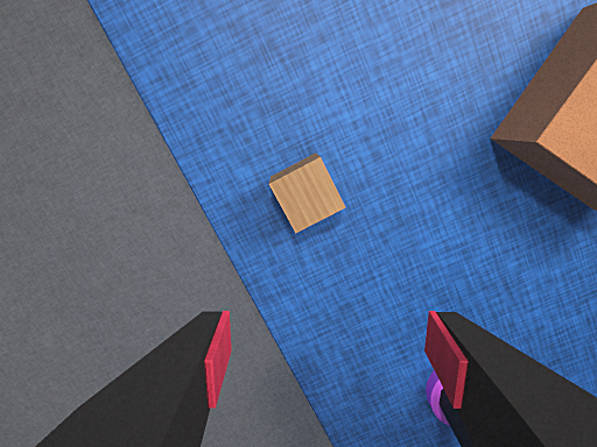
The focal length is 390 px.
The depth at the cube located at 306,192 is 14 inches.
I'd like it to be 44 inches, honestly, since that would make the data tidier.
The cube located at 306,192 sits 14 inches from the camera.
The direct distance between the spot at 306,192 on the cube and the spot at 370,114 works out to 4 inches.
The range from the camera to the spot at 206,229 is 50 inches.
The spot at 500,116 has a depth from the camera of 16 inches.
